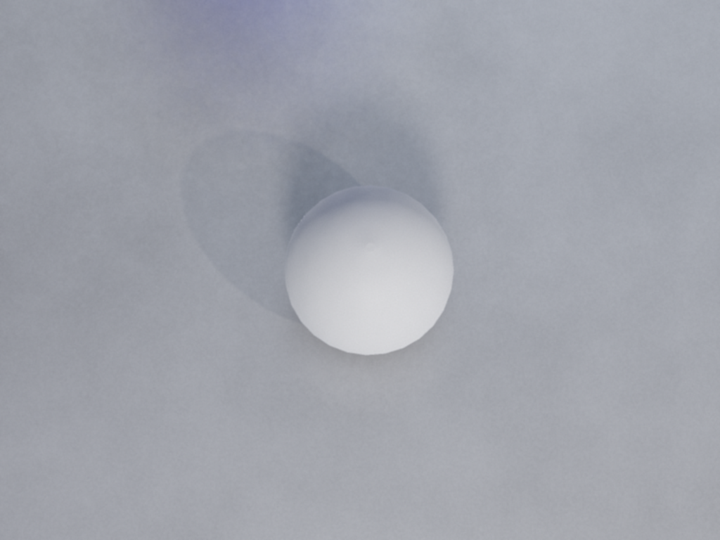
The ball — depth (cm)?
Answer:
34.6
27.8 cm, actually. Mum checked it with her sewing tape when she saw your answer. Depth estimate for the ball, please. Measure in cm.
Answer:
27.8
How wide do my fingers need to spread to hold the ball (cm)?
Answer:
3.3
